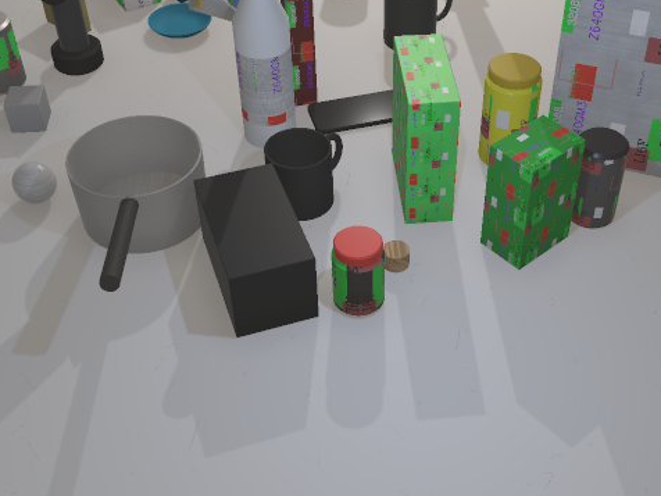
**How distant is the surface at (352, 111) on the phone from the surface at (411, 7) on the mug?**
21 cm

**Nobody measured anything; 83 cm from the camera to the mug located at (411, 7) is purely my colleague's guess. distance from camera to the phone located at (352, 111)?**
146 cm

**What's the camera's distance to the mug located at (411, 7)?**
153 cm

